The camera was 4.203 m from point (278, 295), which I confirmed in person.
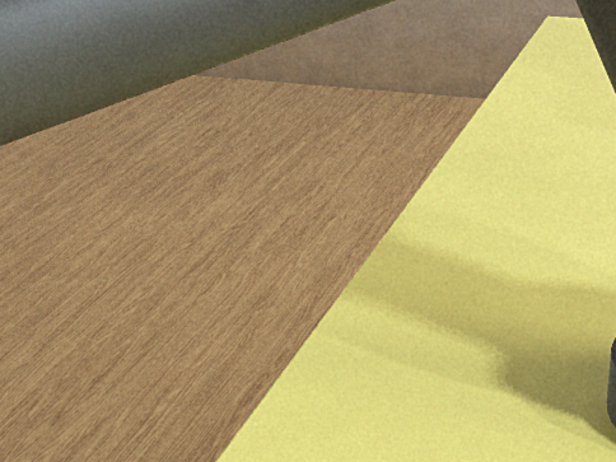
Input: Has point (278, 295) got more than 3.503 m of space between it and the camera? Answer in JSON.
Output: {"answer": true}
